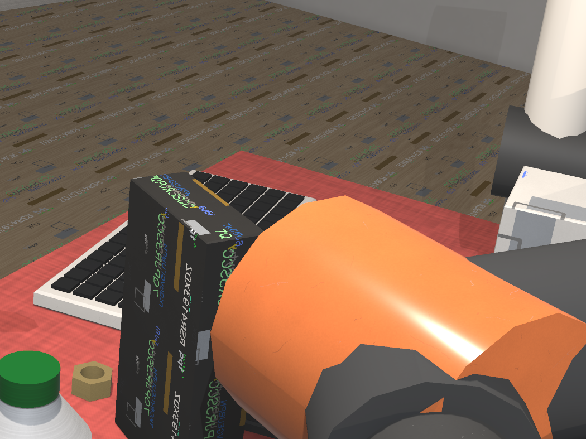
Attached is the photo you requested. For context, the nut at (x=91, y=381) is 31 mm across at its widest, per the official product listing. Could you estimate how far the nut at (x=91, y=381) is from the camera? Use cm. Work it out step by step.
Actual span ~ 3.1 cm, as given
Endpoints: (72, 380), (111, 382)
Span in the image = sqrt((111 - 72)**2 + (382 - 380)**2) = 39 px
Focal length ~ 1120 px
Depth = focal length * actual span / span in the image = 1120 * 3.1 / 39 = 89.0 cm
